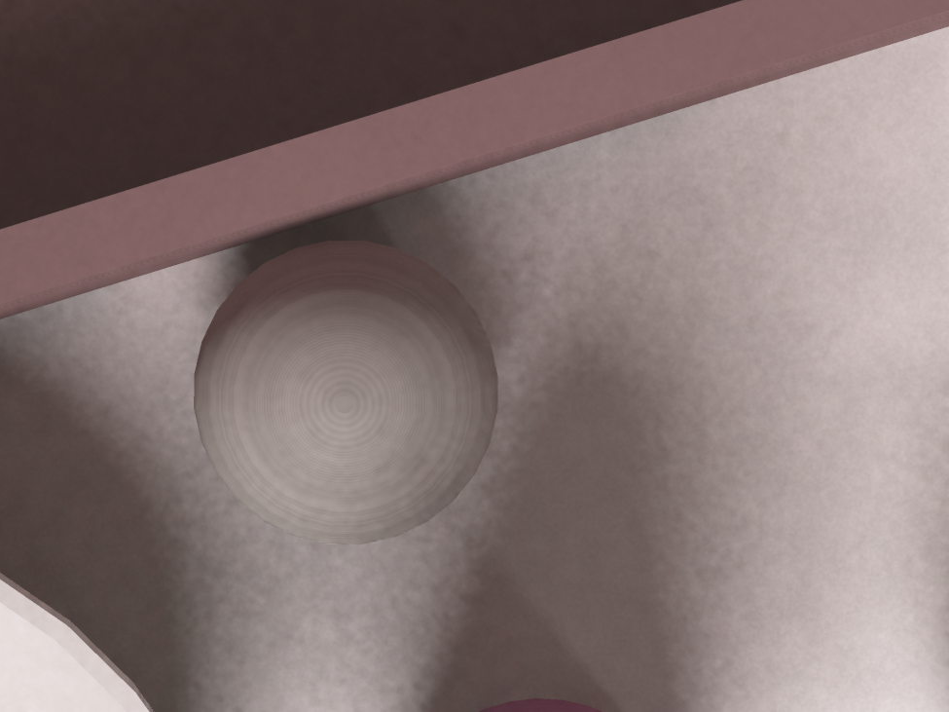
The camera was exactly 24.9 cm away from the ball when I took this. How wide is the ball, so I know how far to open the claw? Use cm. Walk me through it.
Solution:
Depth ≈ 24.9 cm (as stated)
Edges: (194, 392), (496, 392)
Span in pixels = 496 − 194 = 302 px
Focal length ≈ 1640 px
Physical span = depth × span in pixels ÷ focal length = 24.9 × 302 ÷ 1640 = 4.6 cm
